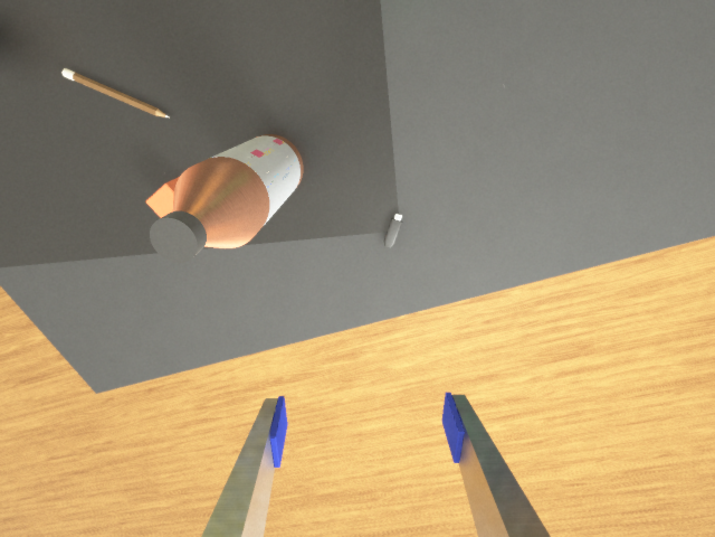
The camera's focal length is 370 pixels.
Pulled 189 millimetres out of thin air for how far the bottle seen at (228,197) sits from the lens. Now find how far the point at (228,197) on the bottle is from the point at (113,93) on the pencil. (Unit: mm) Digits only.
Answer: 251
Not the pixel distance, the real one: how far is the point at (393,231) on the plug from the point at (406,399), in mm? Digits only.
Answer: 1574
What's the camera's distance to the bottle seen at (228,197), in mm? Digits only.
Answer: 261
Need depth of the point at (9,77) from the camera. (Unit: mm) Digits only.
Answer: 400
